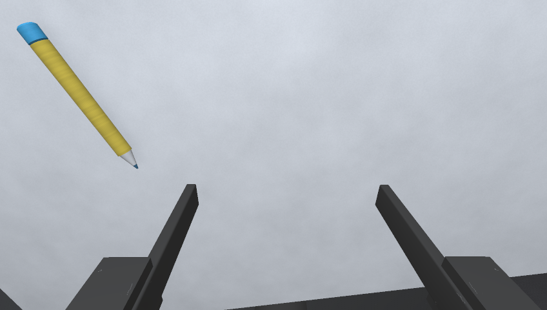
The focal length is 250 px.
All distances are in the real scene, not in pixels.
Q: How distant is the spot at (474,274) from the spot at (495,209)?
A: 0.18 m.
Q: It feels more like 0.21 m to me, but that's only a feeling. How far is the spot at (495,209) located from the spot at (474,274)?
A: 0.18 m.
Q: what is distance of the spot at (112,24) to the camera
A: 0.145 m.
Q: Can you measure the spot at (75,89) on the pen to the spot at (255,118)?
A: 0.112 m.
